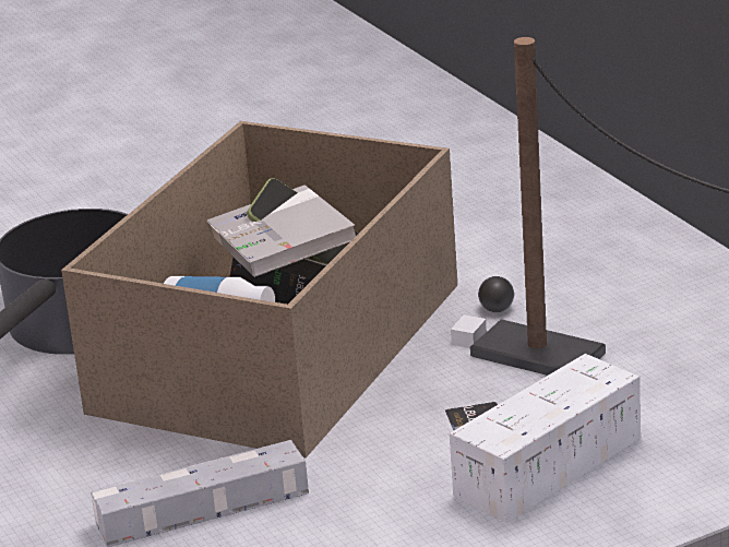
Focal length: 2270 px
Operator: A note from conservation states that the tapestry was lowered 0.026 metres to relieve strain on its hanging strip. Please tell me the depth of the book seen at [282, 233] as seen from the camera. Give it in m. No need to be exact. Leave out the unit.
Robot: 2.4
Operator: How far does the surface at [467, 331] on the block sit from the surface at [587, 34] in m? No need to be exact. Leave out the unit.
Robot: 0.5
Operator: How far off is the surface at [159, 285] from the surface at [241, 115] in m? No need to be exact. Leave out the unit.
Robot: 0.8
